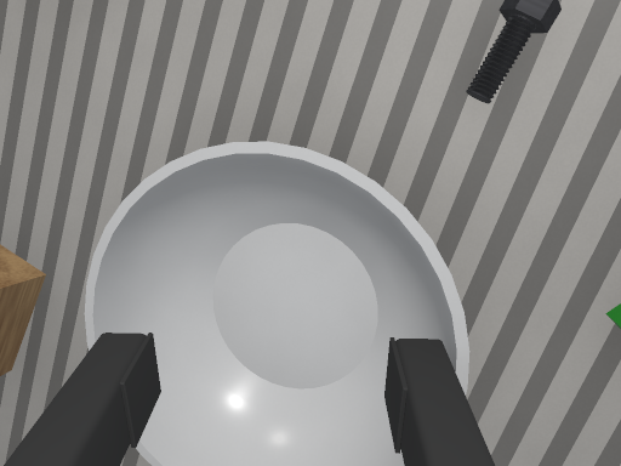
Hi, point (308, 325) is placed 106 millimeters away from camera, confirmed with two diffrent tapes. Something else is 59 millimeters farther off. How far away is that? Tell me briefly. That would be 165 millimeters.
